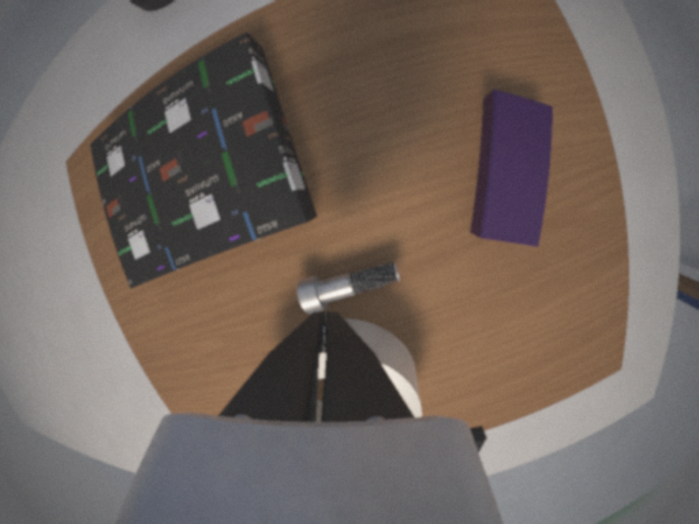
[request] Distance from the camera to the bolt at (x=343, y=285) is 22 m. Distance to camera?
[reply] I think there's been a mix-up: it looks like 0.192 m, not 22 m.
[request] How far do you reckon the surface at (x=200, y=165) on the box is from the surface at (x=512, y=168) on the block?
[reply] 0.199 m
